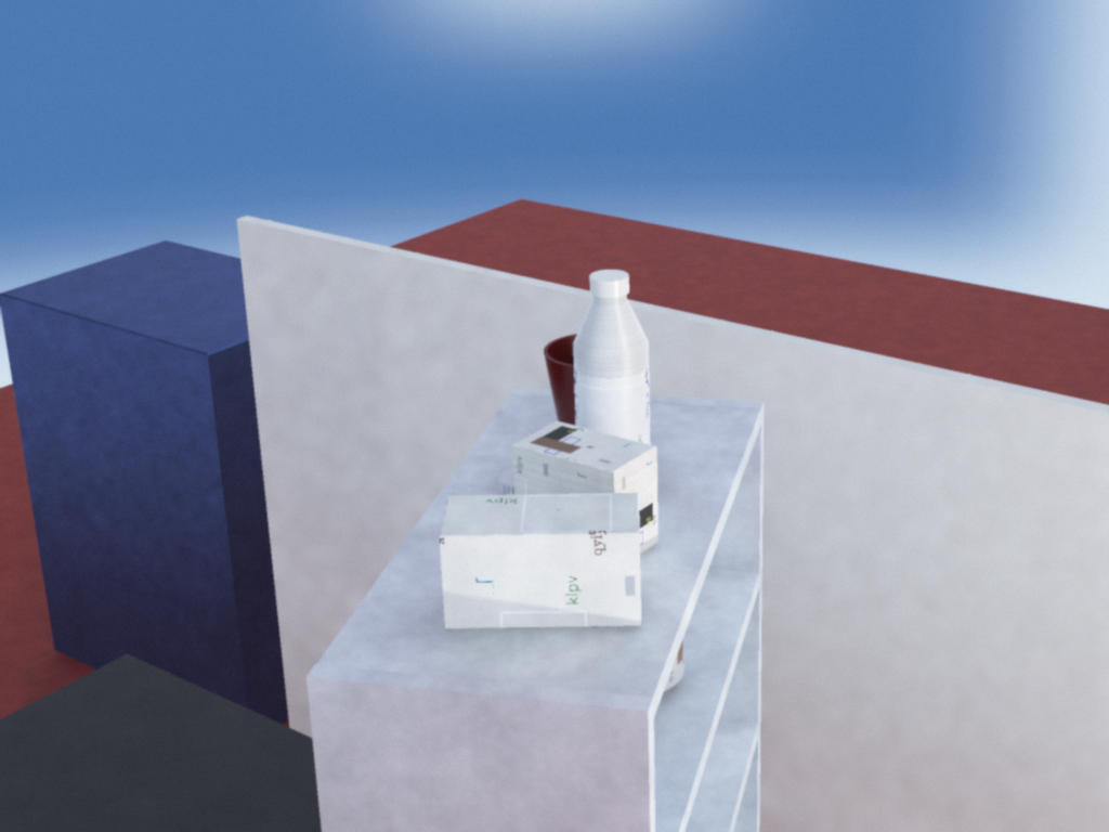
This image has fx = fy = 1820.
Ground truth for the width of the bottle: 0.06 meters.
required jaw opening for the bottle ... 0.06 meters.
